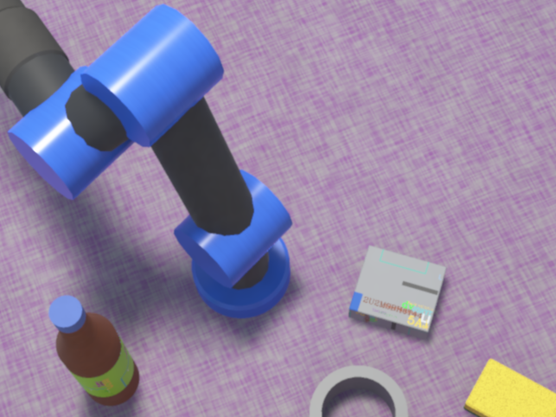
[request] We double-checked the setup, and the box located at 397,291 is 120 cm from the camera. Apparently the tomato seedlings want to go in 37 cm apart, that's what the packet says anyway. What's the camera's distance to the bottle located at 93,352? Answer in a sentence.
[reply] In camera coordinates, the bottle located at 93,352 has a depth of 105.1 cm.
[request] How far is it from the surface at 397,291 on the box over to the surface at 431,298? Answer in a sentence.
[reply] The distance from the surface at 397,291 on the box to the surface at 431,298 is 3.7 cm.
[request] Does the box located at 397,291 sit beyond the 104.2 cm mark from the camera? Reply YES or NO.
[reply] YES
